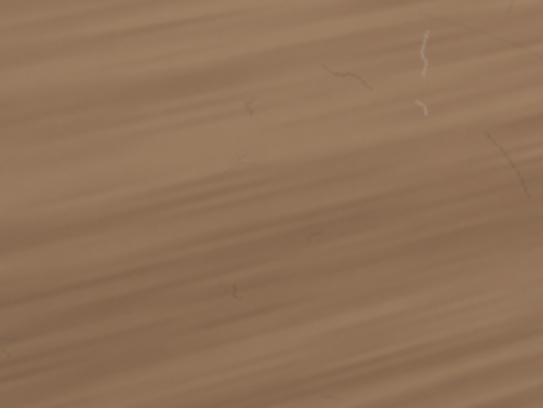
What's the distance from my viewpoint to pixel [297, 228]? approximately 156 millimeters
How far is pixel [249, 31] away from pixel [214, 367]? approximately 57 millimeters
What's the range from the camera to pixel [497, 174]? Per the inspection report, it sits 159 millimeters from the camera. 159 millimeters
